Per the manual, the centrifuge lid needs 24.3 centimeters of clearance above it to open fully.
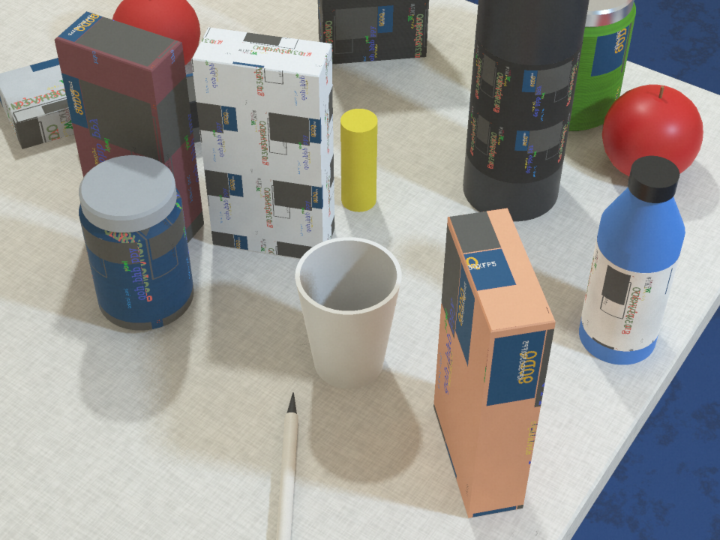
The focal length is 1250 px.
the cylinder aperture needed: 2.7 centimeters.
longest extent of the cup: 10.1 centimeters.
